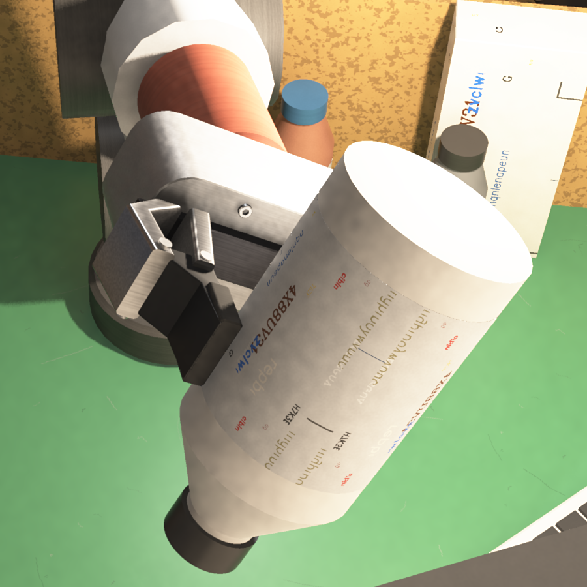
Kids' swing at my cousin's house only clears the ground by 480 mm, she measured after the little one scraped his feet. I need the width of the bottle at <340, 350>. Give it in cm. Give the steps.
Depth ≈ 44.0 cm
Opposite edges: (238, 313), (410, 429)
Span in the image = √((410 - 238)² + (429 - 313)²) = 207 px
Focal length ≈ 1440 px
Real span = depth · span in the image / focal length = 44.0 · 207 / 1440 = 6.3 cm
